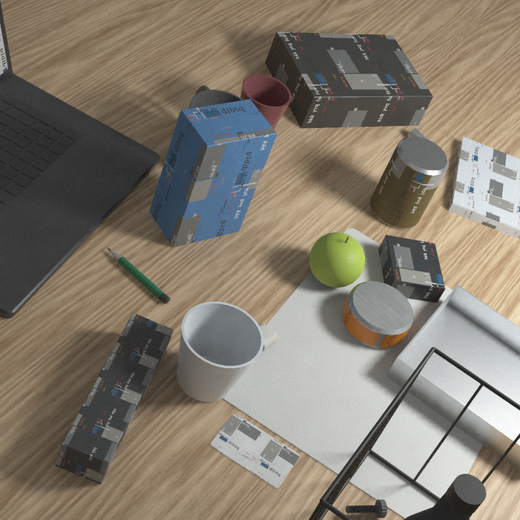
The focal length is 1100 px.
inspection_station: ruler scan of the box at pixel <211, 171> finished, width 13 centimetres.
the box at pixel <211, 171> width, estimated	13 centimetres
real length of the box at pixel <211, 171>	21 centimetres
